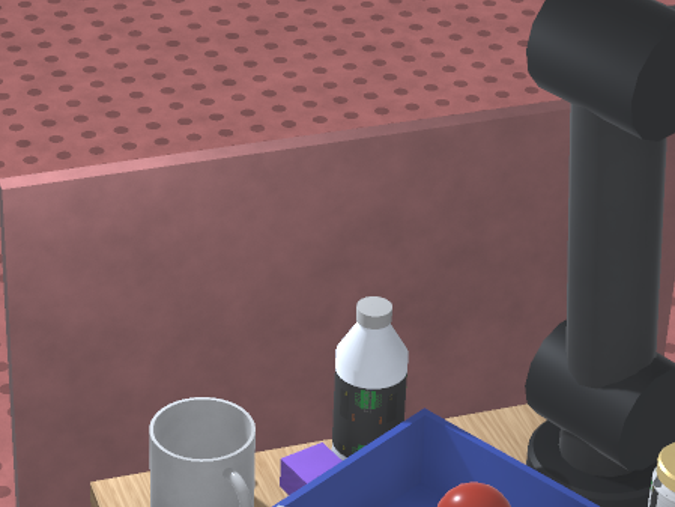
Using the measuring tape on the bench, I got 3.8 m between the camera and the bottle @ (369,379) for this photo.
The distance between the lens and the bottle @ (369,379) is 3.8 m.
